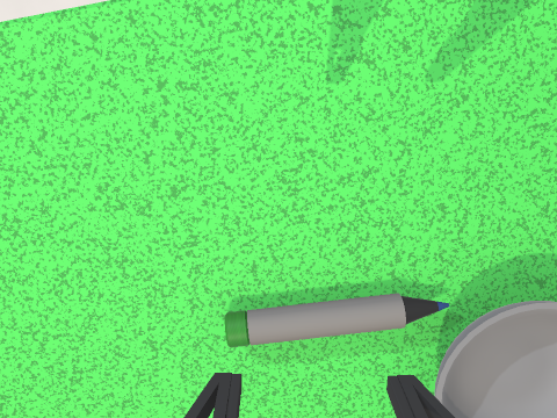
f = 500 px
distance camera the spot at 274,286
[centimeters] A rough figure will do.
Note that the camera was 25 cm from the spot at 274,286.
25
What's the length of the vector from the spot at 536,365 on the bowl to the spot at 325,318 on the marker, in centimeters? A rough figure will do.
12
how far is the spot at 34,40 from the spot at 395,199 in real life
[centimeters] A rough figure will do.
18
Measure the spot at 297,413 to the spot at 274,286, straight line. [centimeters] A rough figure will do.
8
